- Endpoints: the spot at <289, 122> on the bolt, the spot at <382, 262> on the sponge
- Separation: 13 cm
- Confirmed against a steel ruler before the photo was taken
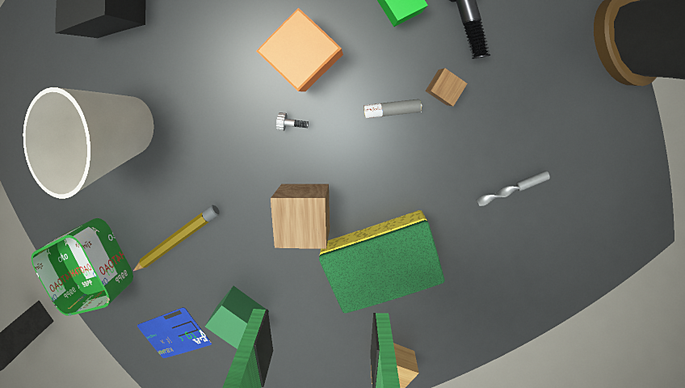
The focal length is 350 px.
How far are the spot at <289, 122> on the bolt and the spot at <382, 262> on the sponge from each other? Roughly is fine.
That's given as 13 cm.
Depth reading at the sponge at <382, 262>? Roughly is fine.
27 cm.
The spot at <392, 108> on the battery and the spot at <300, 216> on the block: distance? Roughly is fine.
It comes to 10 cm.
